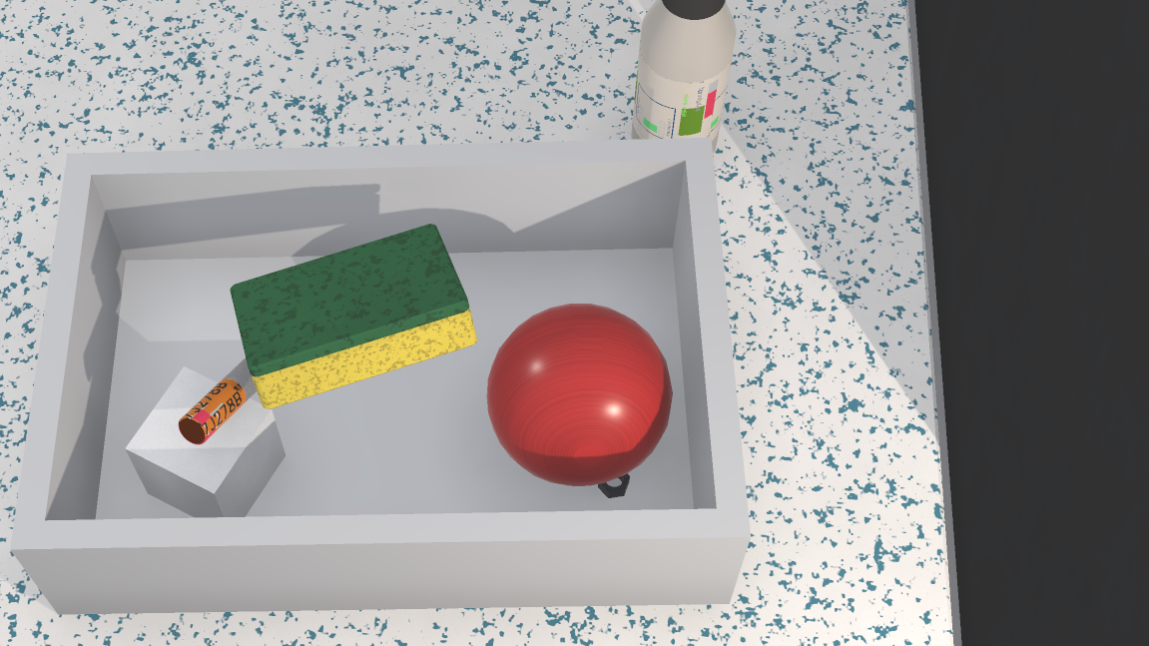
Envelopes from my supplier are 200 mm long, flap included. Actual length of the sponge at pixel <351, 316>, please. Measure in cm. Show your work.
Distance from the camera ≈ 66.8 cm
Opposite edges: (243, 349), (459, 281)
Span in the image = √((459 - 243)² + (349 - 281)²) = 226 px
Focal length ≈ 1570 px
Real span = distance from the camera × span in the image / focal length = 66.8 × 226 / 1570 = 9.6 cm
